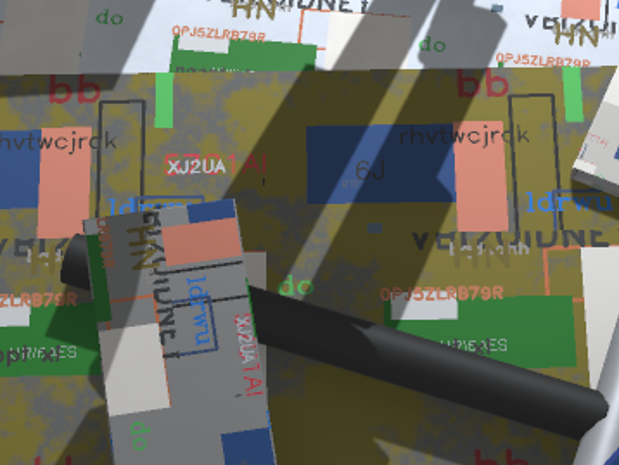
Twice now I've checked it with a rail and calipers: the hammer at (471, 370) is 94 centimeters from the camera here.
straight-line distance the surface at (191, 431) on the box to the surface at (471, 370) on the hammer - 21.6 centimeters
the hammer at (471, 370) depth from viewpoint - 94 centimeters
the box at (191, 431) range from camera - 75 centimeters
